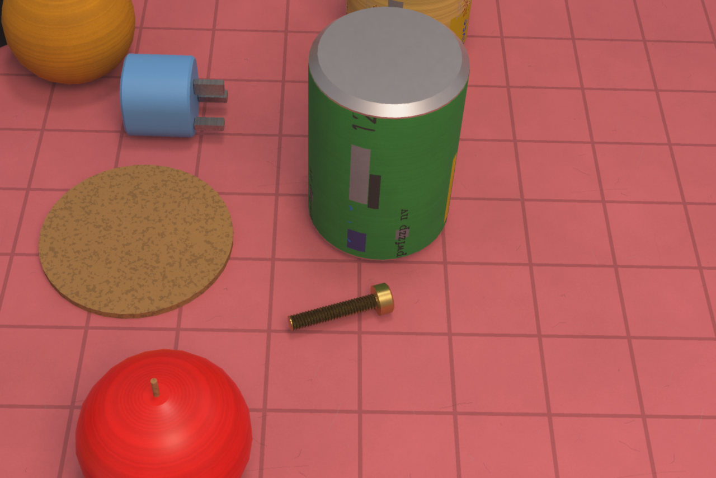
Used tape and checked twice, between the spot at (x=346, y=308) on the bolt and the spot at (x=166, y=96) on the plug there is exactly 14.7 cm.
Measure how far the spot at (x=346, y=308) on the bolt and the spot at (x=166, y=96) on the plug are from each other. 14.7 cm
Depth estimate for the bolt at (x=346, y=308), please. 51.8 cm
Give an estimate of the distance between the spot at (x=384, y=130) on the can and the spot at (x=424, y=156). 2.8 cm
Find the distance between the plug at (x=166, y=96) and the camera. 56.6 cm
